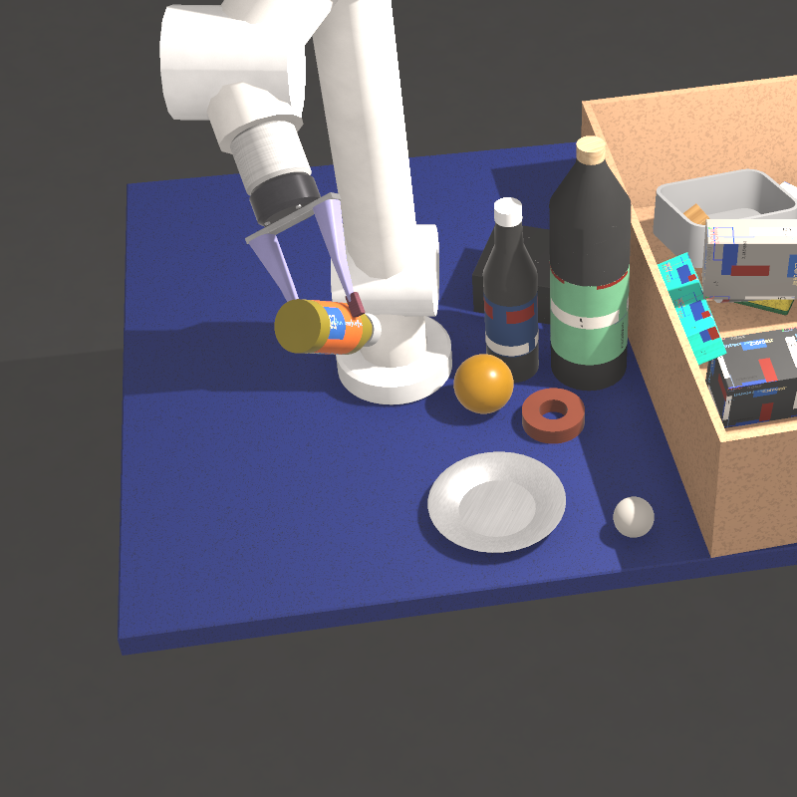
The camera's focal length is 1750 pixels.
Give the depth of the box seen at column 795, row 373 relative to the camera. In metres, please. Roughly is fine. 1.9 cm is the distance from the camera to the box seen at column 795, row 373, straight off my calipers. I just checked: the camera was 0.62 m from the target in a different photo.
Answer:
I think there's been a mix-up: it looks like 1.9 m, not 1.9 cm.
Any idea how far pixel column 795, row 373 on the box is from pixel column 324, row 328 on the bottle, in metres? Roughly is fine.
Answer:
0.6 m
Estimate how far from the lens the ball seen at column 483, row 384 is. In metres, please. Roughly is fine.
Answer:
1.9 m
